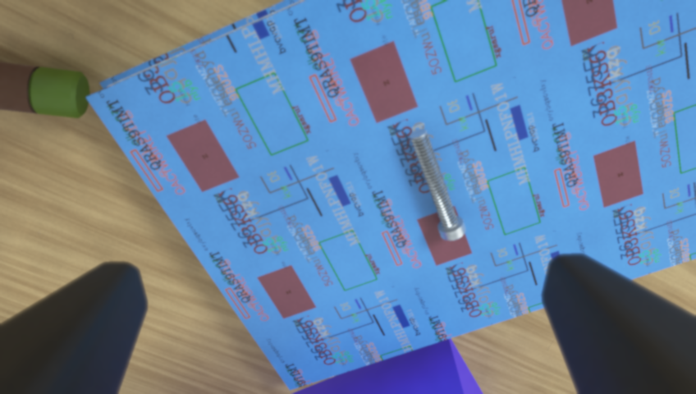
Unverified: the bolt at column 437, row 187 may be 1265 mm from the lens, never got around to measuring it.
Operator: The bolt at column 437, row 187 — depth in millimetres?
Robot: 161
